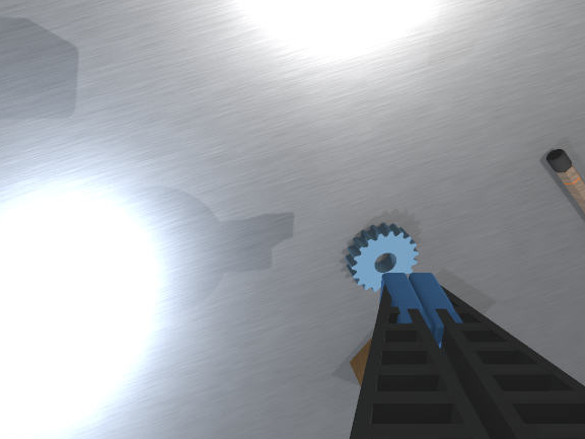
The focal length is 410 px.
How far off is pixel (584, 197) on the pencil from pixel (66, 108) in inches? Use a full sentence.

The segment joining pixel (584, 197) on the pencil and pixel (66, 108) has a length of 9.6 in.

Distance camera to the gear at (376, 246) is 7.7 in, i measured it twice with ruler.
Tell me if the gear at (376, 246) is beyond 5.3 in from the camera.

Yes

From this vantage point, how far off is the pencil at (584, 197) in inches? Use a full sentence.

In camera coordinates, the pencil at (584, 197) has a depth of 8.4 in.

